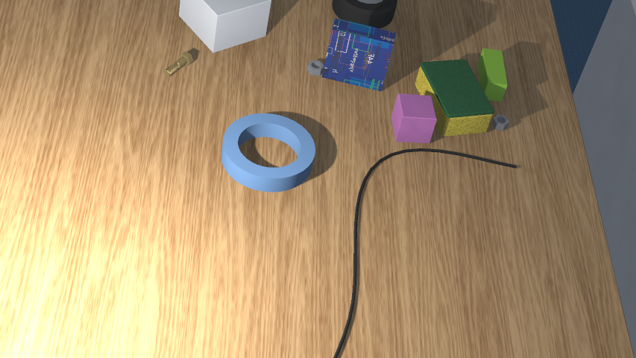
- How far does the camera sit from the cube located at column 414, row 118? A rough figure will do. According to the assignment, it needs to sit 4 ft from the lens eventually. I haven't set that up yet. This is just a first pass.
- about 5 ft
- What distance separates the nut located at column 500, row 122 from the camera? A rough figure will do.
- about 5 ft
